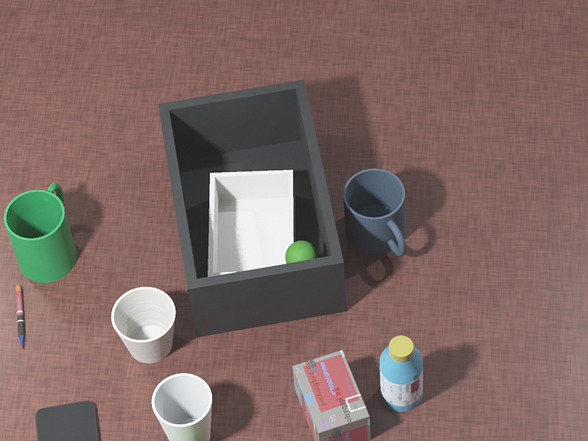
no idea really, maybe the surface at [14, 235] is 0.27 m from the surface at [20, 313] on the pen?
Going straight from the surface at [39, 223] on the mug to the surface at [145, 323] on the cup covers 0.21 m.
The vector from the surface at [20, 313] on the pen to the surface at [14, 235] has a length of 0.11 m.
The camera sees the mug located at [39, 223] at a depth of 2.51 m.
